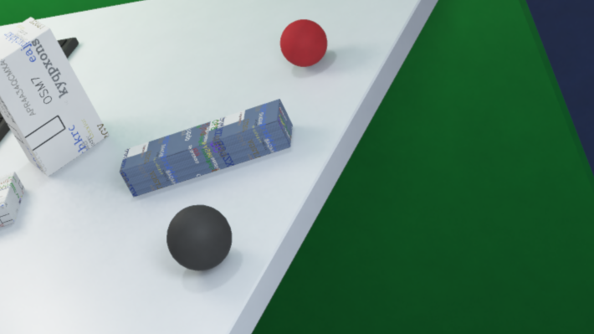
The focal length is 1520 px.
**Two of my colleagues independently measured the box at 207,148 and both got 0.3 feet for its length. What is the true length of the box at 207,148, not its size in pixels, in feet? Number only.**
0.3

